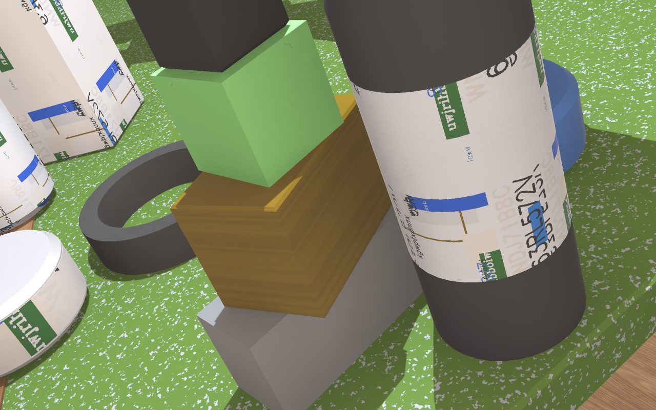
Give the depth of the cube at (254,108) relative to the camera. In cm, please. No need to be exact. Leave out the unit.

23

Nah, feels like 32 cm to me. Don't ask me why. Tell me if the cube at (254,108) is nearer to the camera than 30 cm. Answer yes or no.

Yes

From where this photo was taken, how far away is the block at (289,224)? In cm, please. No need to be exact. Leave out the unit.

24

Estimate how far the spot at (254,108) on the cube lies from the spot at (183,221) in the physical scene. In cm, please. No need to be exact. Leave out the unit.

5

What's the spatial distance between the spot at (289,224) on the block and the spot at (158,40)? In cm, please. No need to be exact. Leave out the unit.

7

